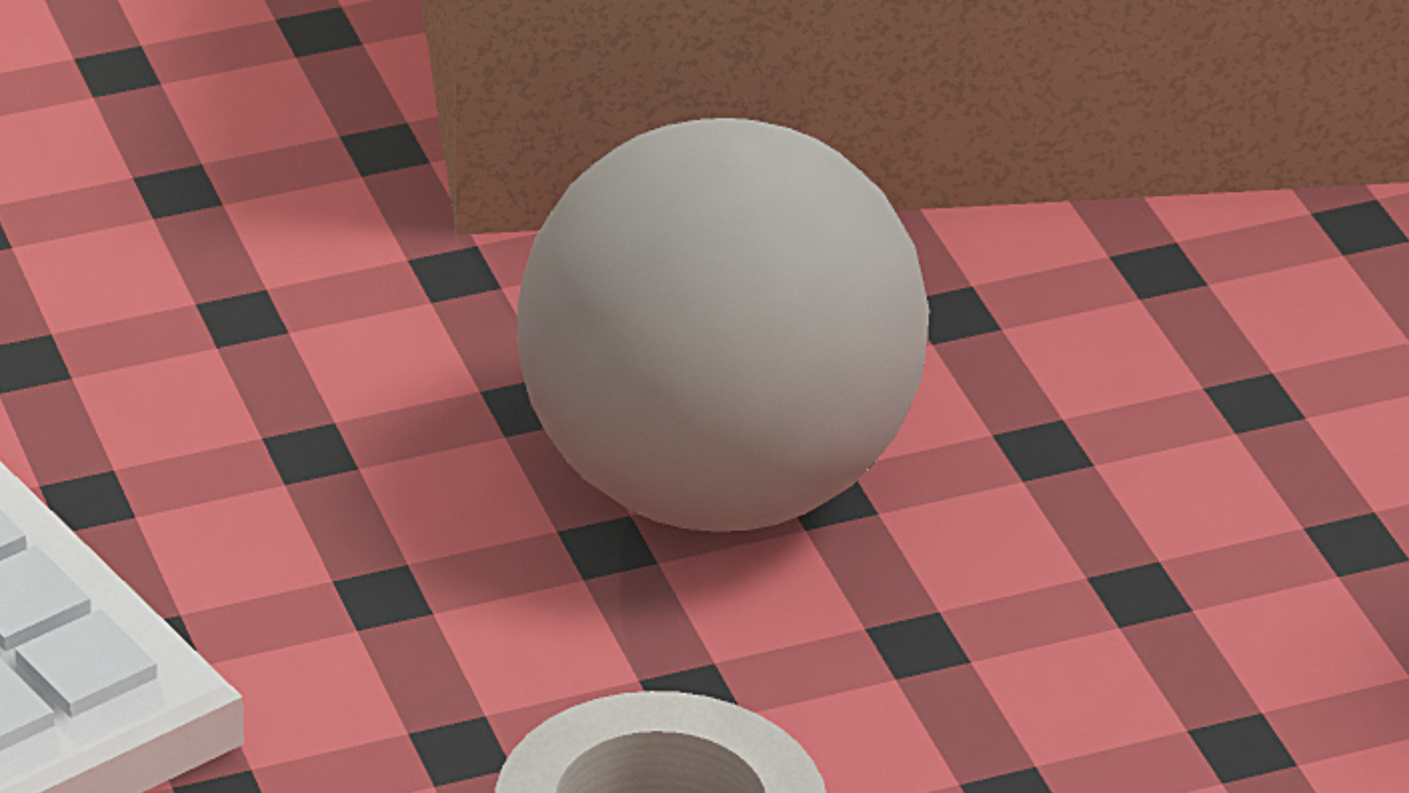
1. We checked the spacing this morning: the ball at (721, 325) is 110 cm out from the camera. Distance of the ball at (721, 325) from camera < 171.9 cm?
Yes.
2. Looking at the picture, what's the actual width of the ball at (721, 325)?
9 cm.
